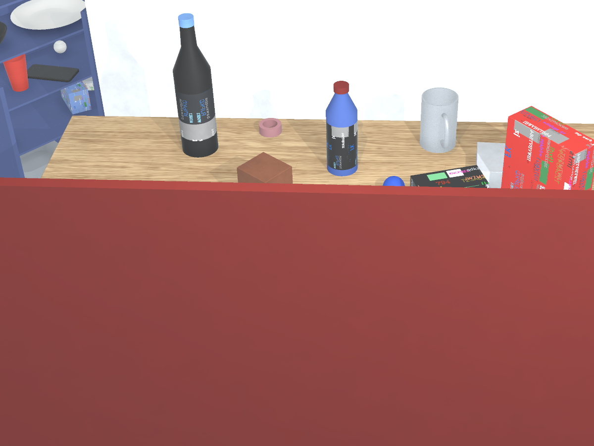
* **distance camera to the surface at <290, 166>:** 1.93 m.
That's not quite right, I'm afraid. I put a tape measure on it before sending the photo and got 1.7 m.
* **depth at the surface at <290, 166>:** 1.7 m.
